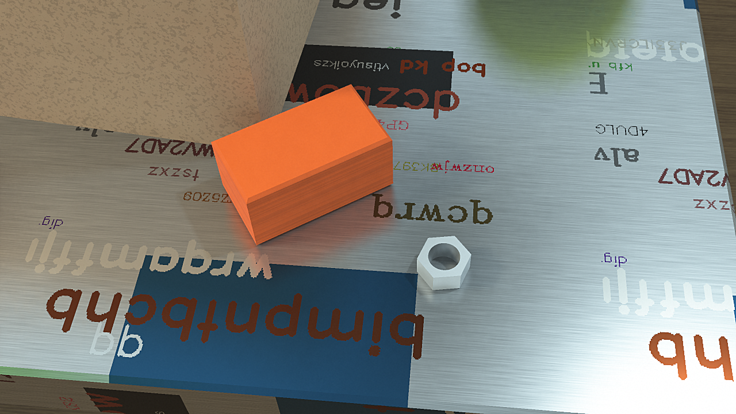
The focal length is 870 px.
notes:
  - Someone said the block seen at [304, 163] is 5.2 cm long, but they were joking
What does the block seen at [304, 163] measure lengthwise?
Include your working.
Depth ≈ 30.7 cm
Edges: (229, 195), (382, 126)
Apparent size = sqrt((382 - 229)^2 + (195 - 126)^2) = 168 px
Real size = depth * apparent size / focal length = 30.7 * 168 / 870 = 5.9 cm
